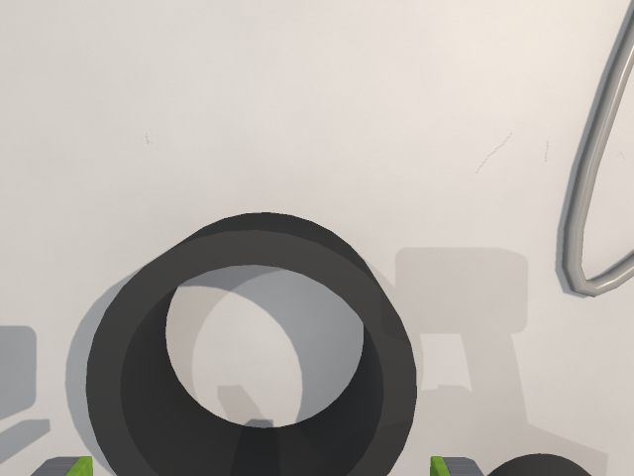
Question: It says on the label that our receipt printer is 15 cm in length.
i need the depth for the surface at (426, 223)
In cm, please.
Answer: 19

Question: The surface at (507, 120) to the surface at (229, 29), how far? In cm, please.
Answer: 10

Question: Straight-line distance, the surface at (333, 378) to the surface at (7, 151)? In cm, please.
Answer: 15

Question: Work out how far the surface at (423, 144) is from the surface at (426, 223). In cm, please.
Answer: 3

